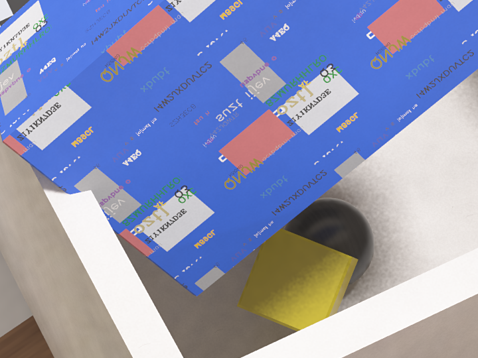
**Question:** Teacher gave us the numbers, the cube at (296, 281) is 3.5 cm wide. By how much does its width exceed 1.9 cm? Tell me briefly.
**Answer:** That would be 1.6 cm.

